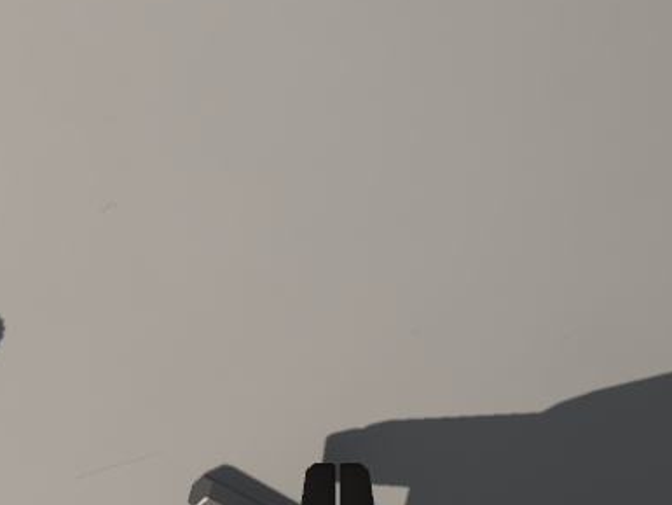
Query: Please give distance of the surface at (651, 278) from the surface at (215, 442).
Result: 9.7 cm.
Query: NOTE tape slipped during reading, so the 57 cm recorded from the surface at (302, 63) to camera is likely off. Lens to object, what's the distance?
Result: 8.1 cm.
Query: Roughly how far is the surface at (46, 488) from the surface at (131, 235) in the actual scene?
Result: 5.3 cm.
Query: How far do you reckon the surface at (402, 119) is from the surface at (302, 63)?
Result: 1.8 cm.
